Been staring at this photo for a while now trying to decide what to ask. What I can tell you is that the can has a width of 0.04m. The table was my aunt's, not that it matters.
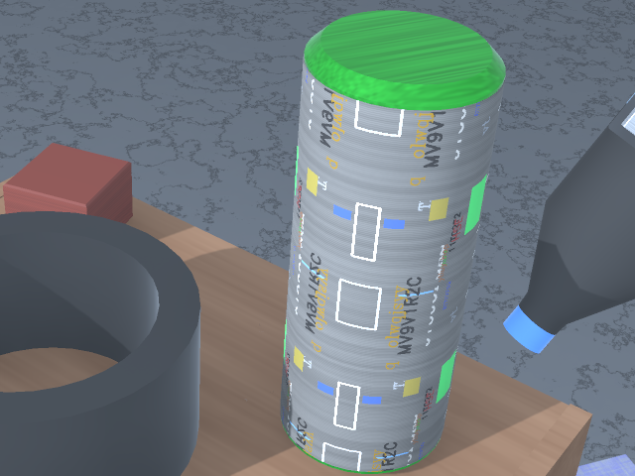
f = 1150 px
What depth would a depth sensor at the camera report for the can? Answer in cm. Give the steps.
True size = 4.0 cm (from the question)
Edges: (292, 226), (473, 258)
Size in the image = sqrt((473 - 292)^2 + (258 - 226)^2) = 184 px
Depth = focal length * true size / size in the image = 1150 * 4.0 / 184 = 25.0 cm
